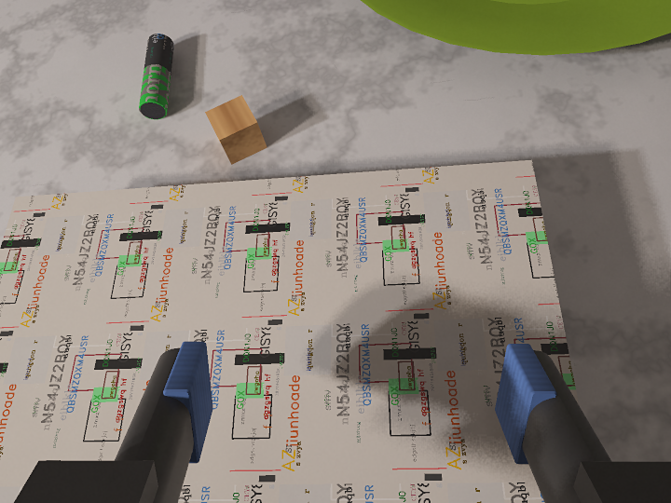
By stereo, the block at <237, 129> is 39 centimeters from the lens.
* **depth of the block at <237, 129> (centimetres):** 39
